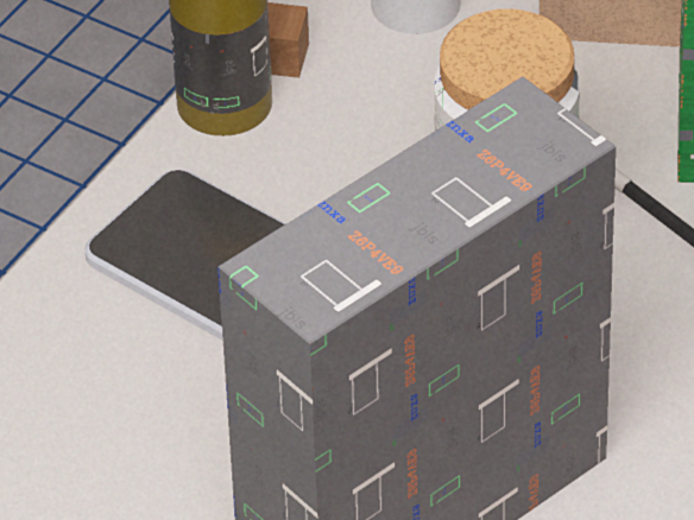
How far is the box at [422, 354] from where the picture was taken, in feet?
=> 5.5 ft
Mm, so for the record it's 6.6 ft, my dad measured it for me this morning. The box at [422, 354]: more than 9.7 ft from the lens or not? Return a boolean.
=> false
